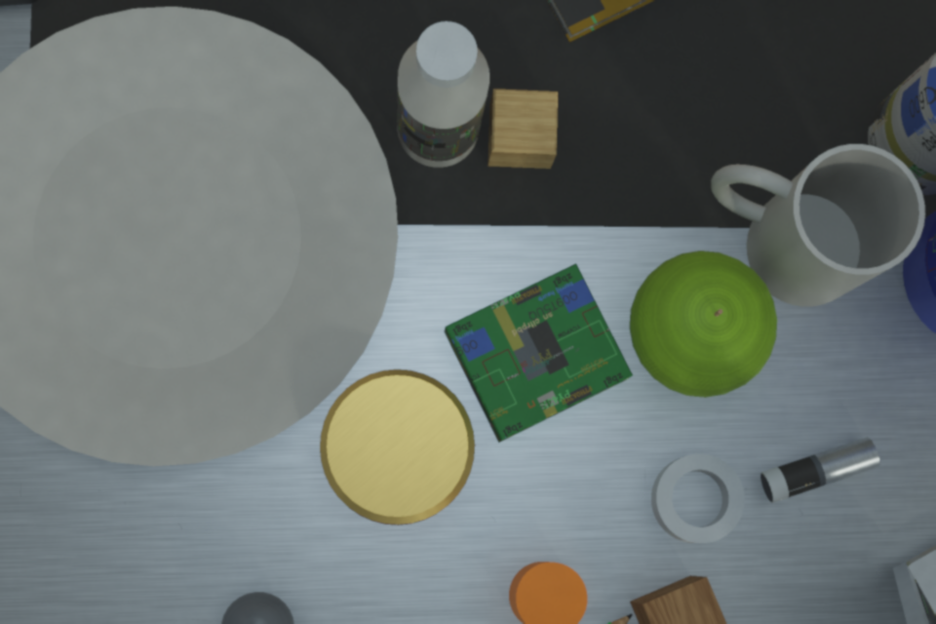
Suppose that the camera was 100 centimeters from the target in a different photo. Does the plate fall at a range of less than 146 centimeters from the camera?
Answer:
yes
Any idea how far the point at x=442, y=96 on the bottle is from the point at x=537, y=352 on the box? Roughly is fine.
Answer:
16 centimeters
